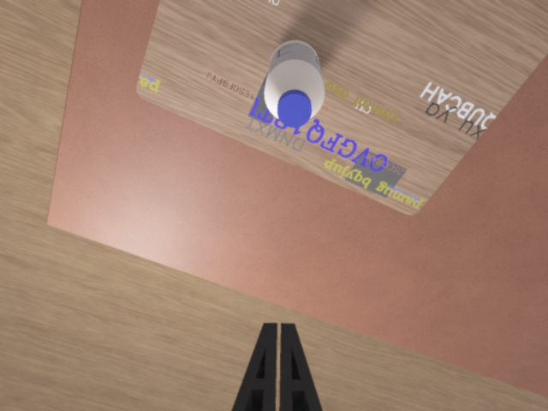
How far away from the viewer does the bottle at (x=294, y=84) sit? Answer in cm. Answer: About 35.4 cm
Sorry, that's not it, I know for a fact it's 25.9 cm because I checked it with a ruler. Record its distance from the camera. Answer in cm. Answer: 25.9 cm
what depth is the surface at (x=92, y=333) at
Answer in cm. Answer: About 129.4 cm
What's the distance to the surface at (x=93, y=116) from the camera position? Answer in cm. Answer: About 37.6 cm
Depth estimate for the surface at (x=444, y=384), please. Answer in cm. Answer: About 136.1 cm
